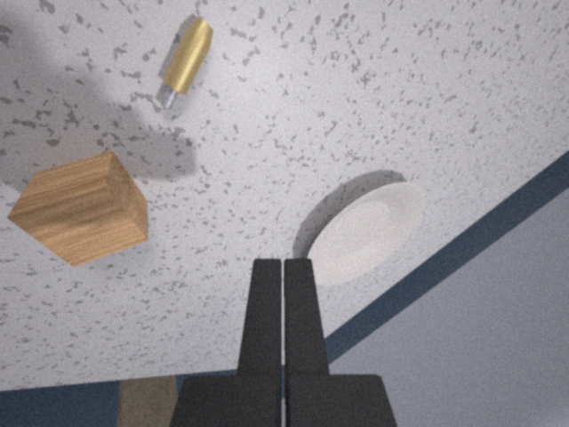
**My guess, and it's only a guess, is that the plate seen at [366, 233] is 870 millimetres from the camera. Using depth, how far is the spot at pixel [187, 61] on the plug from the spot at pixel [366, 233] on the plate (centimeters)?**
25.6

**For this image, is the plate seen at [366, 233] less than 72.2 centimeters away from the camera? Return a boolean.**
True

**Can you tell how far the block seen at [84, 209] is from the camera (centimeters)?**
10.6

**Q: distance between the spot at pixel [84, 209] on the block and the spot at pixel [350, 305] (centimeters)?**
44.9

